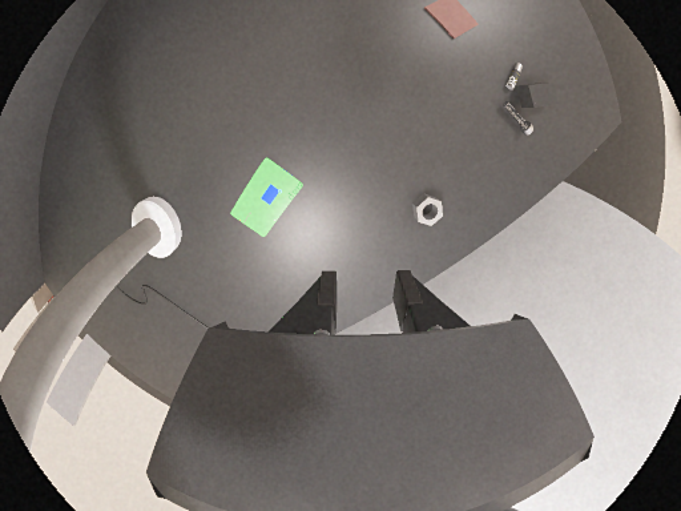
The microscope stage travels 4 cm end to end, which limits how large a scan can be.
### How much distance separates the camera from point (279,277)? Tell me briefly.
The camera sees point (279,277) at a depth of 31.3 cm.

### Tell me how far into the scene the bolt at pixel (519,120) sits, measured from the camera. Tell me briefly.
The bolt at pixel (519,120) sits 18.9 cm from the camera.

